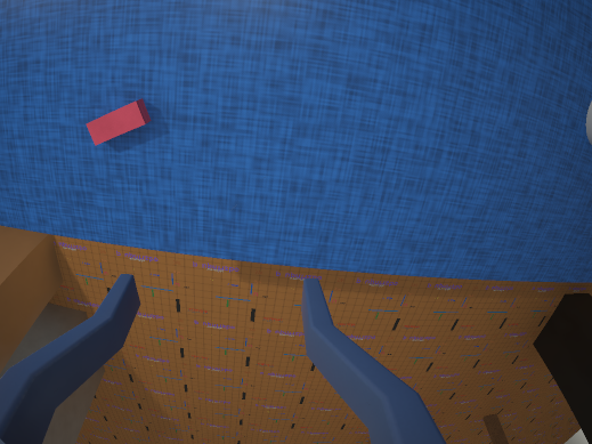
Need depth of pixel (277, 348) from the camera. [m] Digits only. 1.602
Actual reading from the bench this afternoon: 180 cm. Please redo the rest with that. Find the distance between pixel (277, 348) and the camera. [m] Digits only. 1.8
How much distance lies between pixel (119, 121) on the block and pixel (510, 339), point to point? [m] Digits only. 2.431
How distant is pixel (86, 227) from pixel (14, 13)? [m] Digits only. 0.337
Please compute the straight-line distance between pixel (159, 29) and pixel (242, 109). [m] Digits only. 0.14
